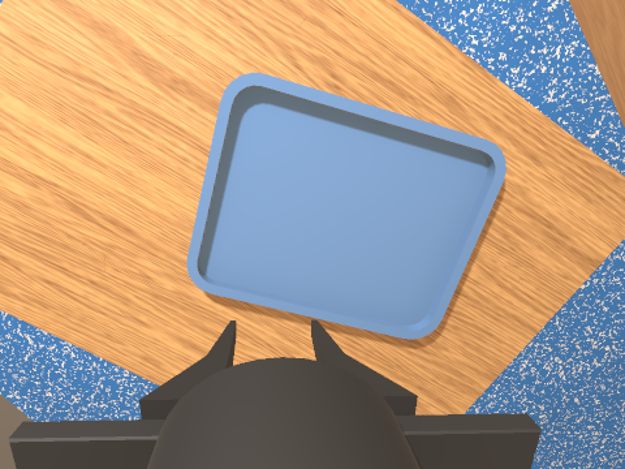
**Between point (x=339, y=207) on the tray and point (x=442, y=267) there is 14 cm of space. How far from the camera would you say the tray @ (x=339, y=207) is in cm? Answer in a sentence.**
The tray @ (x=339, y=207) has a depth from the camera of 36.6cm.

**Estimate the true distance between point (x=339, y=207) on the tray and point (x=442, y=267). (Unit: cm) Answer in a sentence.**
Measured in 3D, the distance from point (x=339, y=207) on the tray to point (x=442, y=267) is 14cm.

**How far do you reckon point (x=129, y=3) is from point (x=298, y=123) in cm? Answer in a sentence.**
From point (x=129, y=3) to point (x=298, y=123) it is 19cm.

